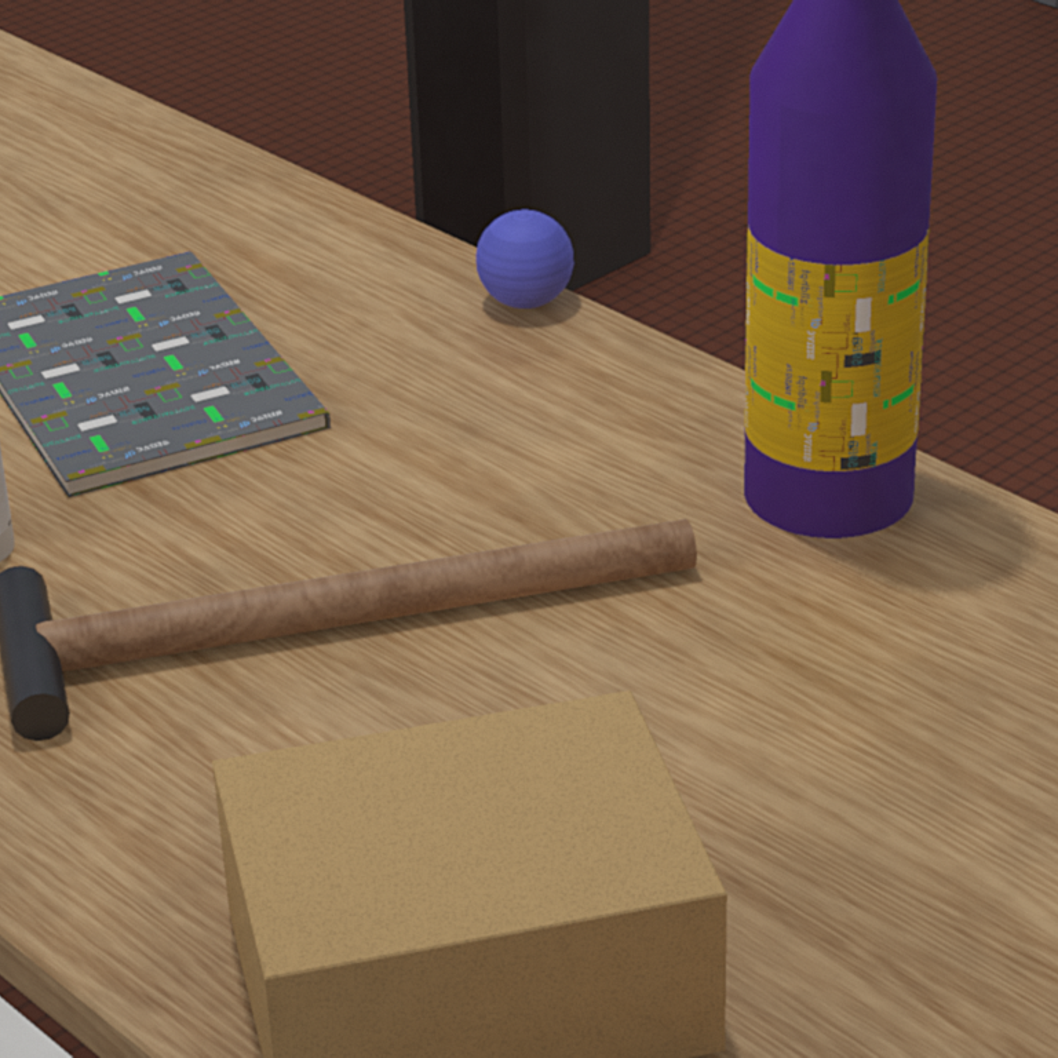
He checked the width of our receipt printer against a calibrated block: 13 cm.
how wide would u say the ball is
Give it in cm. Roughly 5.5 cm.
